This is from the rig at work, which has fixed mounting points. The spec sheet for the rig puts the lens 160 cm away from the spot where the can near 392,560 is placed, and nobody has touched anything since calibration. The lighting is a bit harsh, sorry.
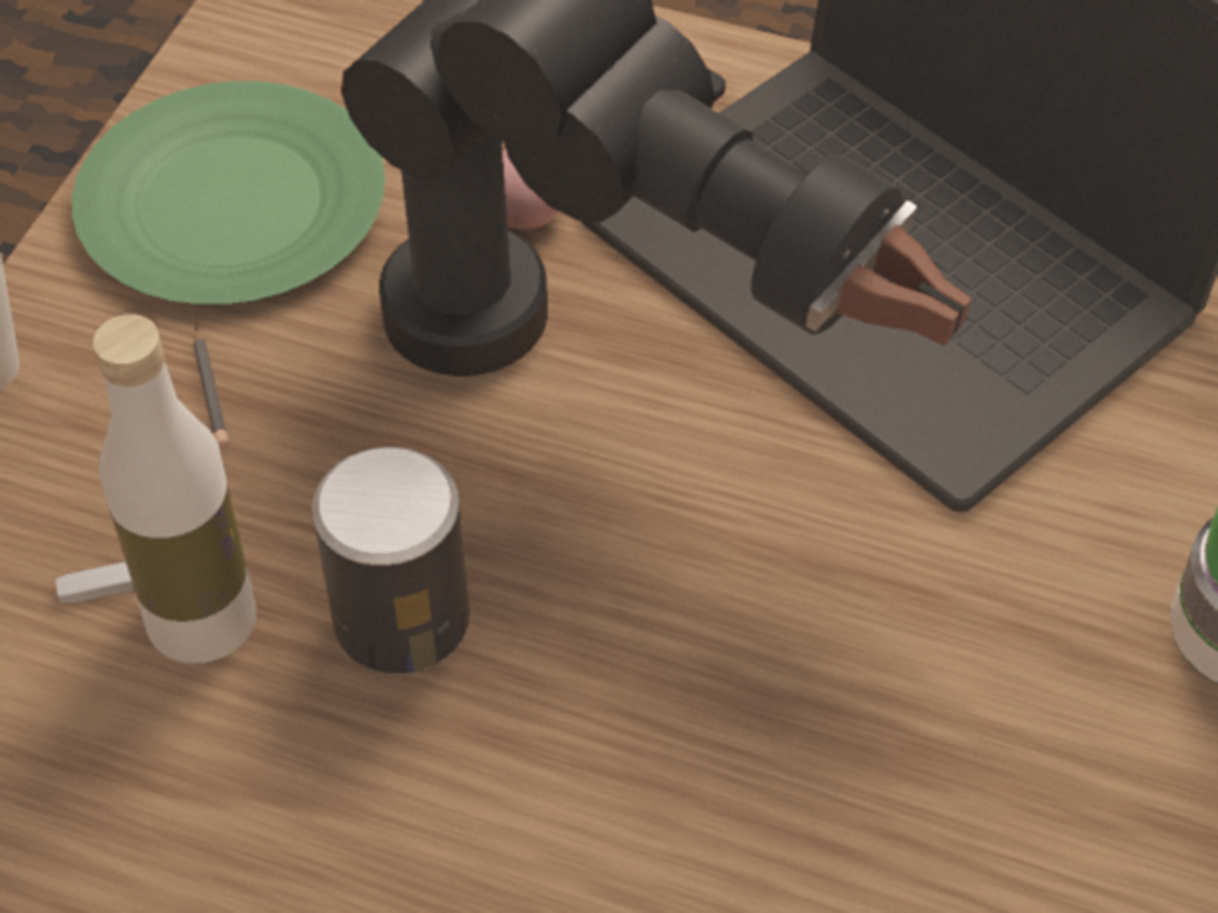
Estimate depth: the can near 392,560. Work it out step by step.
Distance from the camera ~ 160.0 cm (your figure)
So the depth is 160.0 cm.
